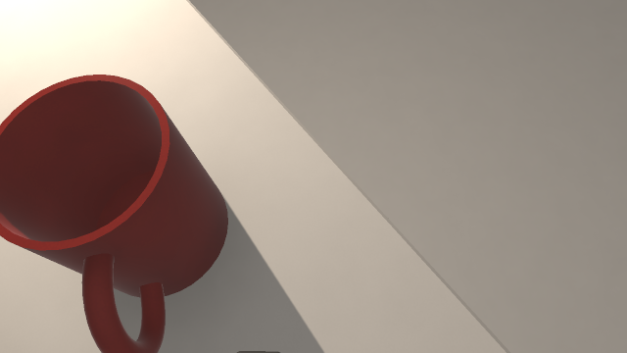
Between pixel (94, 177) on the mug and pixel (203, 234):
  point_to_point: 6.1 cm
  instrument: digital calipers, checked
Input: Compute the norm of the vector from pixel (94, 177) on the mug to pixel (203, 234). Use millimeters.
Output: 61
